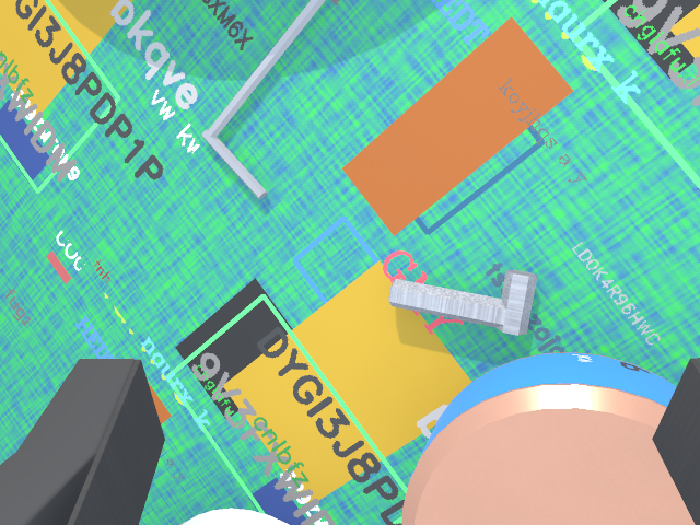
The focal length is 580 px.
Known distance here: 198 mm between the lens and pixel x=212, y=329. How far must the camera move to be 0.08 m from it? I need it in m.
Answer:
That would be 0.118 m.
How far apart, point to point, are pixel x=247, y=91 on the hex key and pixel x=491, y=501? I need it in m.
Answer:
I get 0.134 m.
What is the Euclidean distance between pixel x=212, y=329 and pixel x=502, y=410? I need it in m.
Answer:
0.104 m
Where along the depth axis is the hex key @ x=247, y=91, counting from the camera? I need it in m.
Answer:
It's 0.179 m away.
